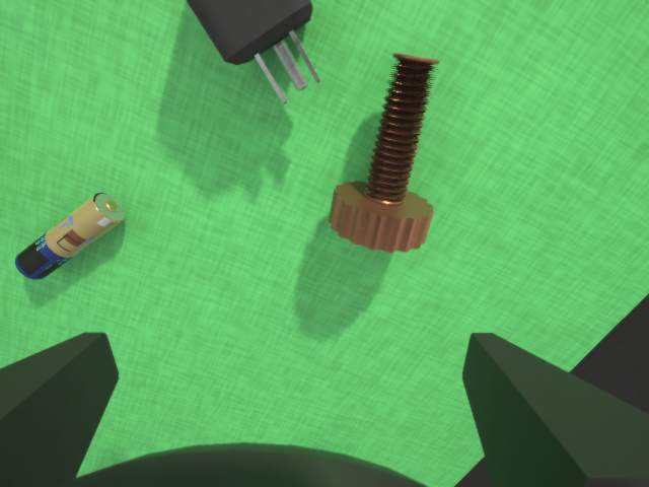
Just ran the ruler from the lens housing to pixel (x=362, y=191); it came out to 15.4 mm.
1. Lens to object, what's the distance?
About 15.4 centimeters, going by the photo. Is 15.4 mm a typo?
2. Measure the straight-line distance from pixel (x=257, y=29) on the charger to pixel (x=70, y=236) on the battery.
They're about 11.4 centimeters apart.
